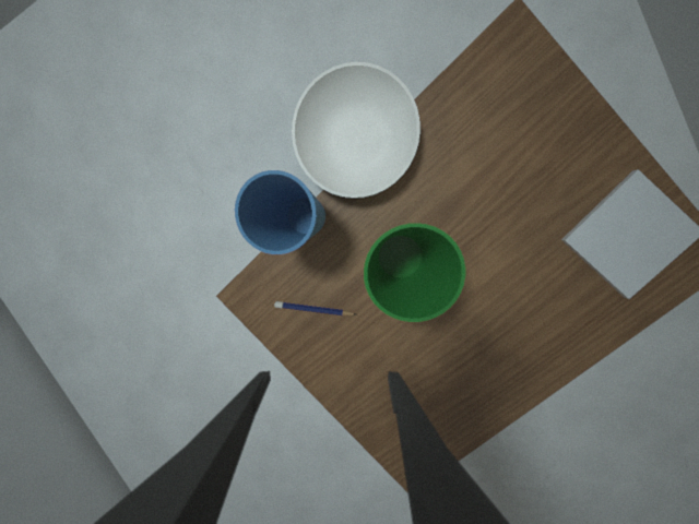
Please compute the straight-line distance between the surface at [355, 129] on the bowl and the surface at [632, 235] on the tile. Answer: ~319 mm
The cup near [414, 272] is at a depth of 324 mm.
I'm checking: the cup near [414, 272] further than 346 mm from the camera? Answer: Nope
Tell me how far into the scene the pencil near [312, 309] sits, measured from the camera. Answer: ~338 mm
